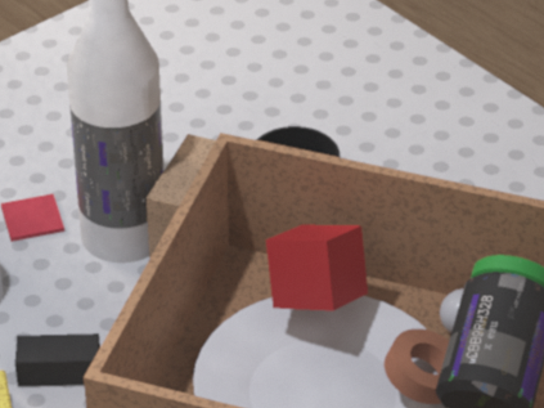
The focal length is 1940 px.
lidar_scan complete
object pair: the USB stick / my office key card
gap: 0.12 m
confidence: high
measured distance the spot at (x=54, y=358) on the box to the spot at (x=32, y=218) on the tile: 0.2 m
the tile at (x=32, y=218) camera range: 1.72 m
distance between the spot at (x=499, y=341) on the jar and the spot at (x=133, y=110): 0.35 m
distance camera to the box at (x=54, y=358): 1.55 m
